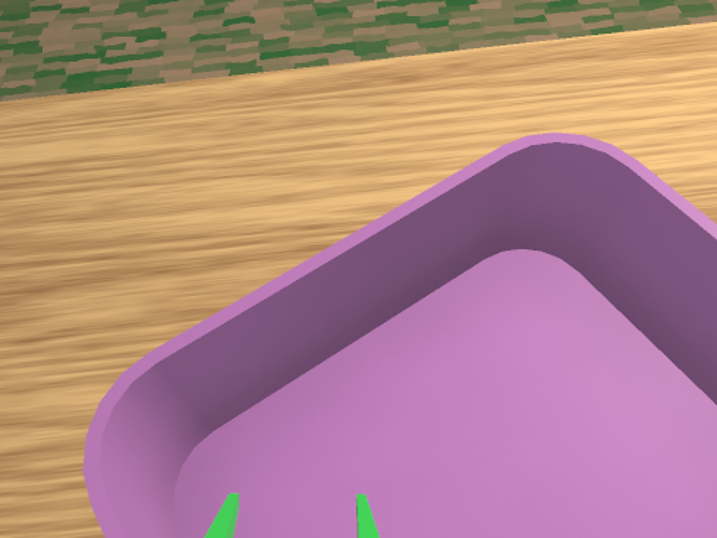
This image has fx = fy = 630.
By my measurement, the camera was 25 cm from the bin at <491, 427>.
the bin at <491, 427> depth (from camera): 25 cm
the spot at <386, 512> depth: 23 cm
